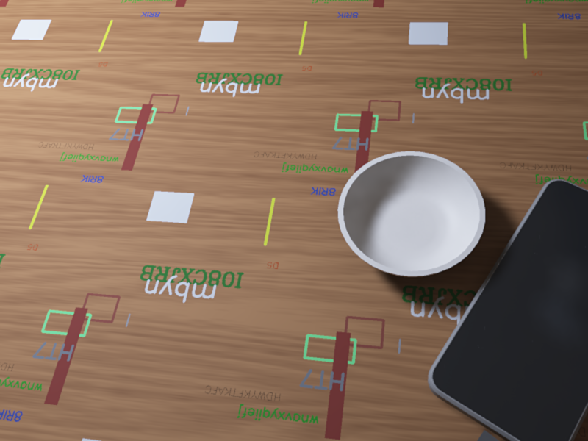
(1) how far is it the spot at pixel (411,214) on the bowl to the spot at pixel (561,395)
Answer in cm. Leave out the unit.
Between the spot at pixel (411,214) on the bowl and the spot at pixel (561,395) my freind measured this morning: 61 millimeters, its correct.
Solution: 6.1
